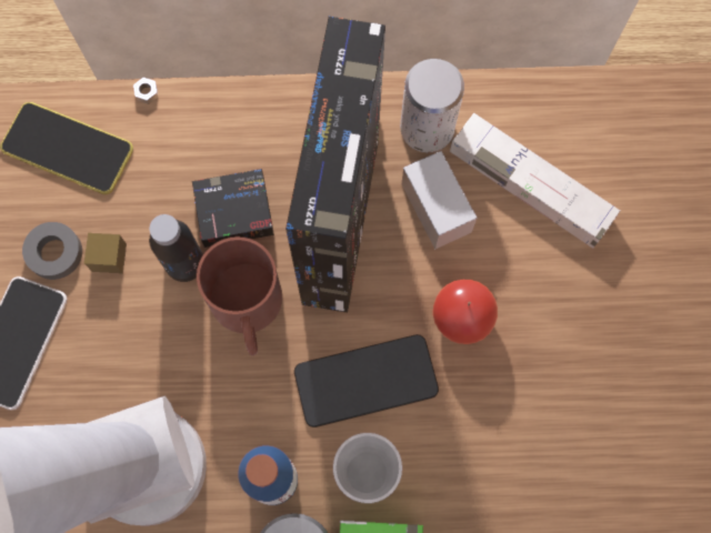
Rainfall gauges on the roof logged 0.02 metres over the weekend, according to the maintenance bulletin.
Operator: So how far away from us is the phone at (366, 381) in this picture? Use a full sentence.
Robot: The range from the camera to the phone at (366, 381) is 1.128 metres.
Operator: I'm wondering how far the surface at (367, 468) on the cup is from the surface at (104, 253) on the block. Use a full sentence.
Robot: The distance from the surface at (104, 253) on the block to the surface at (367, 468) on the cup is 0.382 metres.
